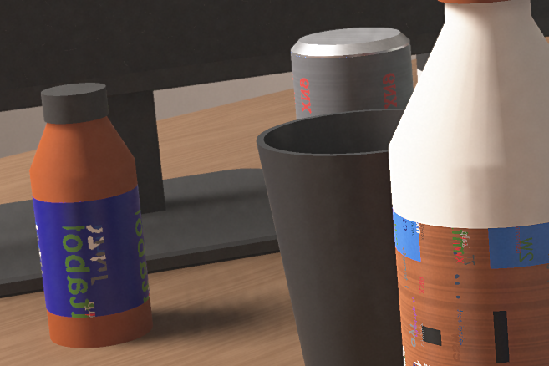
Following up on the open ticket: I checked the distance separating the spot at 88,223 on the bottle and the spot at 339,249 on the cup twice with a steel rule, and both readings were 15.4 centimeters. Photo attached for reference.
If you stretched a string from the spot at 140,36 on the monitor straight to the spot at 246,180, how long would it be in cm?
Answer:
Approximately 13.4 centimeters.
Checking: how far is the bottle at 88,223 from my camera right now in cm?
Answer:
Approximately 77.2 centimeters.
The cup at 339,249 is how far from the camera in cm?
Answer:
Approximately 66.4 centimeters.
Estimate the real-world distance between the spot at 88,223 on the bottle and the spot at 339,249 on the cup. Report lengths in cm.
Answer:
15.4 centimeters.
